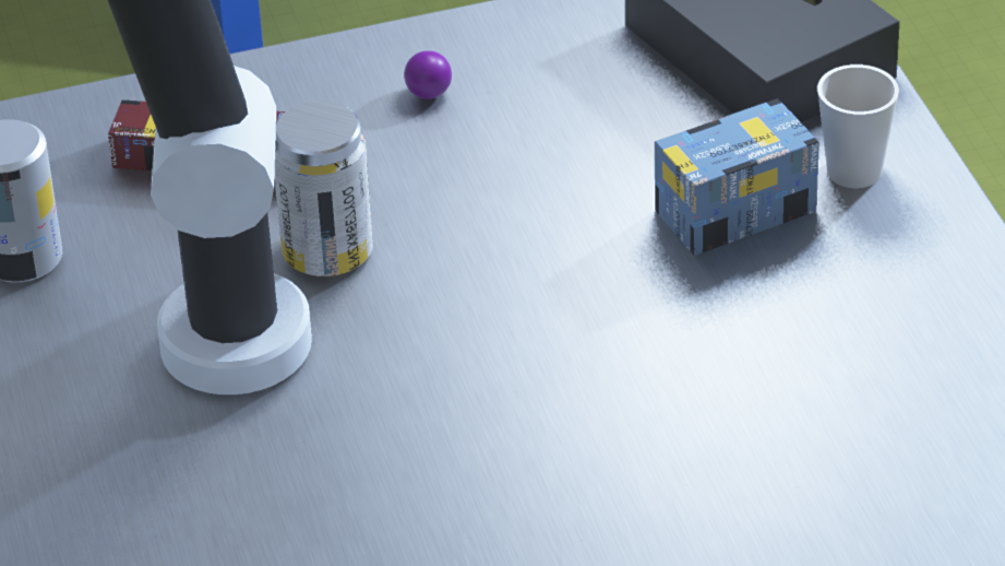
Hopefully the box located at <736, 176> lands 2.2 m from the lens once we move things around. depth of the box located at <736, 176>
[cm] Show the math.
Actual span ≈ 14.4 cm
Edge pixels: (654, 205), (819, 146)
Span in the image = √((819 − 654)² + (205 − 146)²) = 175 px
Focal length ≈ 3230 px
Distance from the camera = focal length × actual span / span in the image = 3230 × 14.4 / 175 = 265.8 cm
